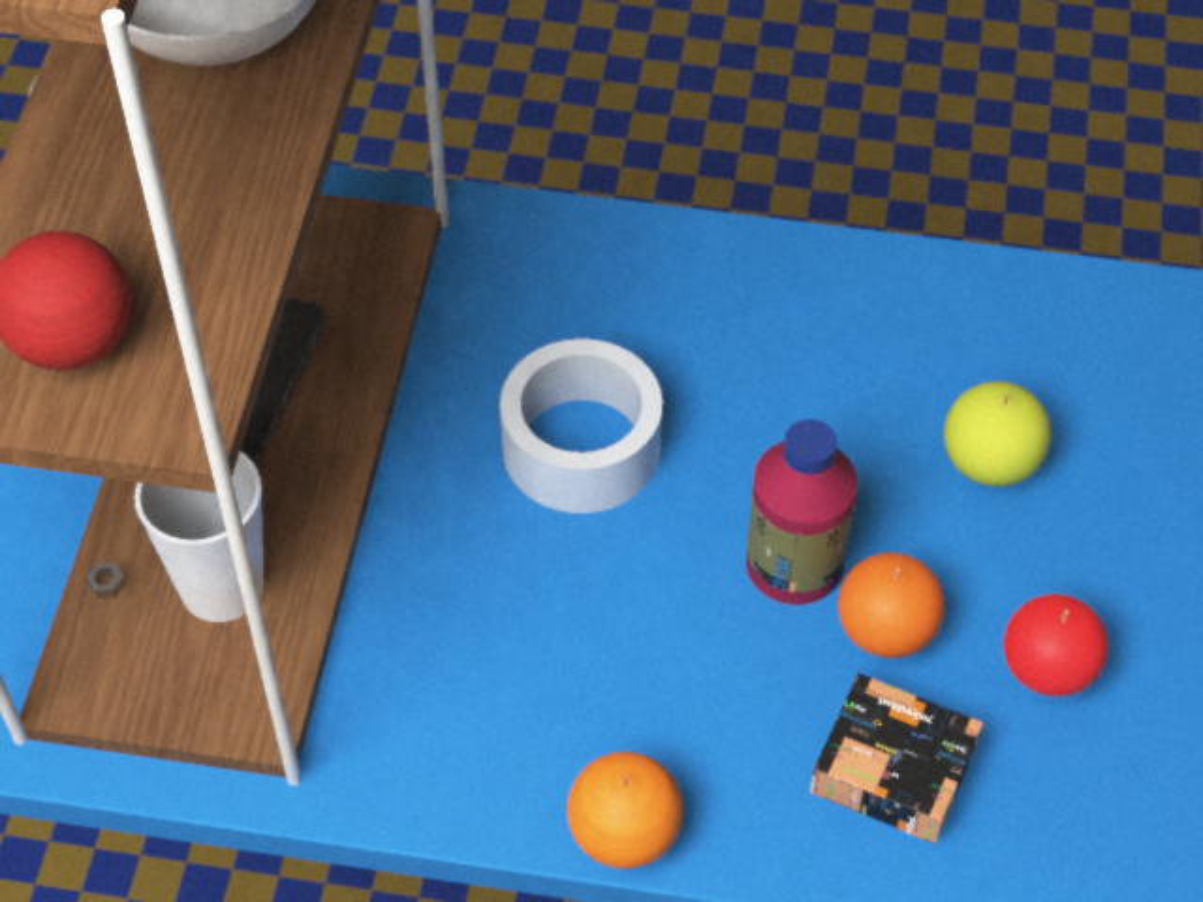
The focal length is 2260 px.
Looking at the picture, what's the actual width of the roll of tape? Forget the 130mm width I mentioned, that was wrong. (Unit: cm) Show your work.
Distance ≈ 140.0 cm
Opposite edges: (502, 426), (660, 426)
Size in the image = 660 − 502 = 158 px
True size = distance × size in the image ÷ focal length = 140.0 × 158 ÷ 2260 = 9.8 cm
